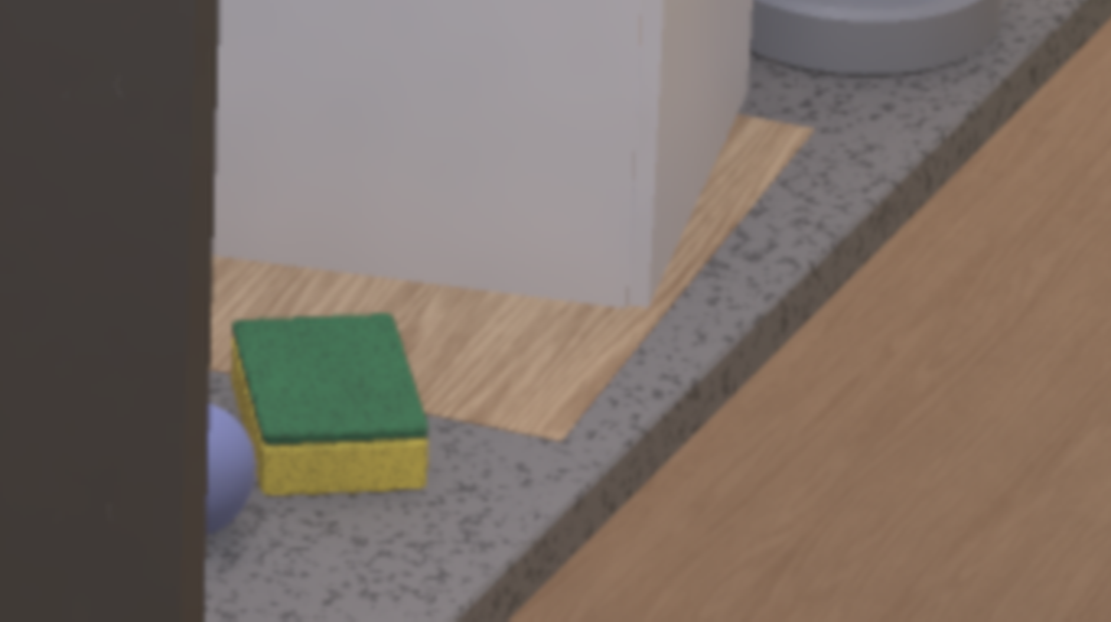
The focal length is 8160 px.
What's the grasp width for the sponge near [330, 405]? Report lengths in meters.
Approx. 0.07 m
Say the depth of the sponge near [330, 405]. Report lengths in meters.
Approx. 3.39 m
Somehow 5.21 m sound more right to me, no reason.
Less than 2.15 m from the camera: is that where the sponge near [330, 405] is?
No
